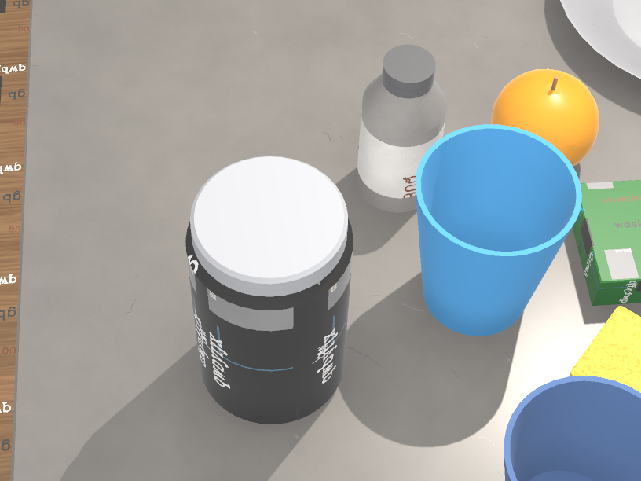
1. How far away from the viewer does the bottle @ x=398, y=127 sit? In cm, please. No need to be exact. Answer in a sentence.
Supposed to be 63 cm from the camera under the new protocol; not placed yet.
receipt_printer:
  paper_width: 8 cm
The distance between the lens and the bottle @ x=398, y=127 is 72 cm.
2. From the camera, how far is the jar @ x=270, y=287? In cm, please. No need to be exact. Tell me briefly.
The depth of the jar @ x=270, y=287 is 58 cm.
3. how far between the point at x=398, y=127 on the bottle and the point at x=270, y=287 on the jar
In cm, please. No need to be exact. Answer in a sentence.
The 3D distance between the point at x=398, y=127 on the bottle and the point at x=270, y=287 on the jar comes to 18 cm.
